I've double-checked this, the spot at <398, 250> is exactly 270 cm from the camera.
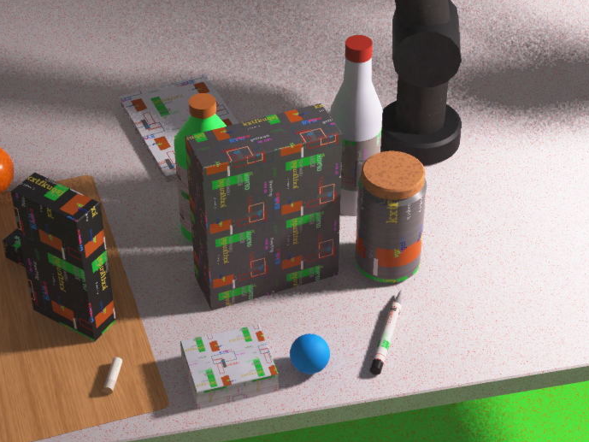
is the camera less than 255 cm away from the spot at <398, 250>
No.
